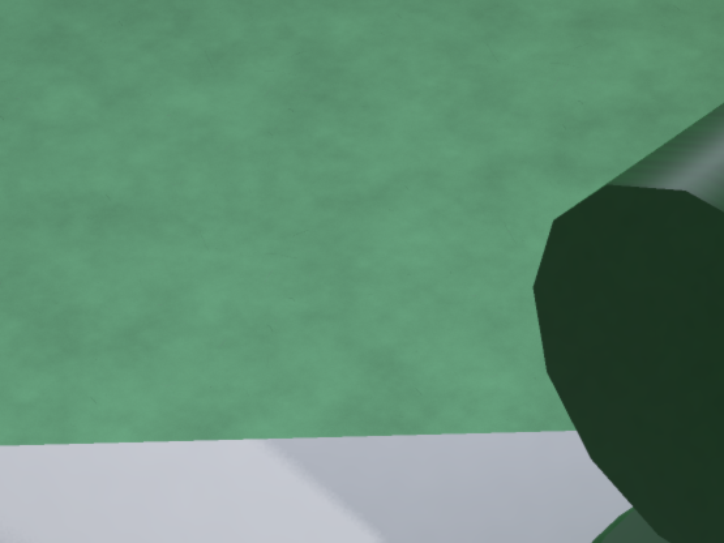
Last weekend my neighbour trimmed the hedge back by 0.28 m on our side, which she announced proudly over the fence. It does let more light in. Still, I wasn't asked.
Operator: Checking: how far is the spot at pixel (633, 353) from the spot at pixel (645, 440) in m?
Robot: 0.025
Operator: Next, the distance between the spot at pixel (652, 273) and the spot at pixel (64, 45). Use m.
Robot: 1.876
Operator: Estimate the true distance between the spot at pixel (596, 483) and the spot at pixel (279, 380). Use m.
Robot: 1.306
